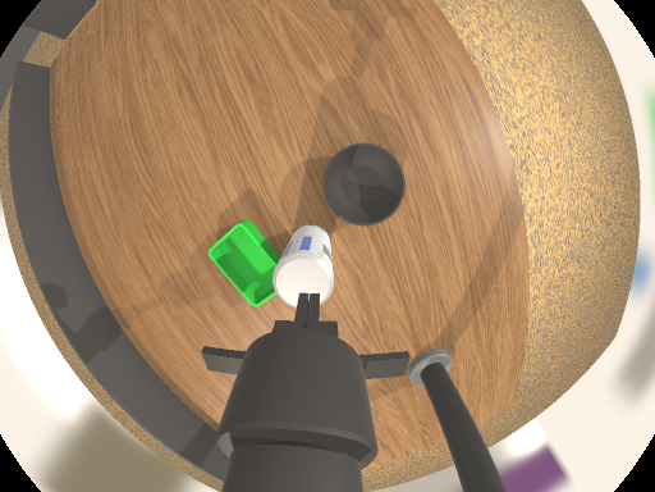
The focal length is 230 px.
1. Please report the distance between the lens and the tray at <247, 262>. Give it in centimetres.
32.6 centimeters or so.
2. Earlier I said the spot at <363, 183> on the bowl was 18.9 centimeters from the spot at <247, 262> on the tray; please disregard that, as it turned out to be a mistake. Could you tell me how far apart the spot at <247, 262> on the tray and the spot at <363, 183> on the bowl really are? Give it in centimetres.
About 19.6 centimeters, straight-line.
